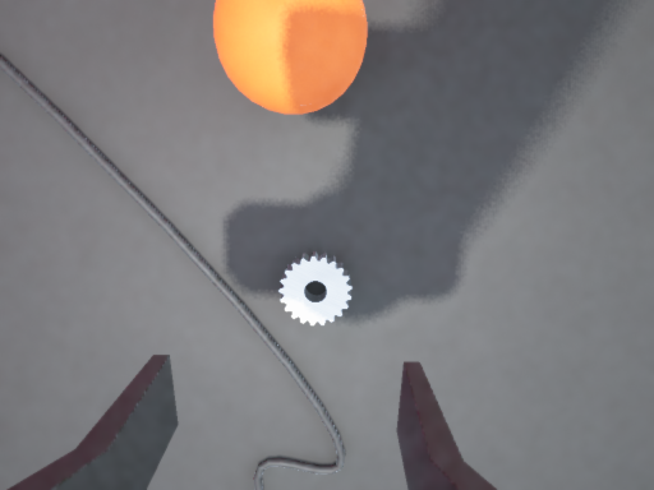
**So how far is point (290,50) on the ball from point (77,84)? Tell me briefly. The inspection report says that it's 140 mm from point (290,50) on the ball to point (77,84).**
140 mm

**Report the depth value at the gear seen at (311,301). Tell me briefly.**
Depth: 234 mm.

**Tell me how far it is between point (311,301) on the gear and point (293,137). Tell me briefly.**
I get 94 mm.

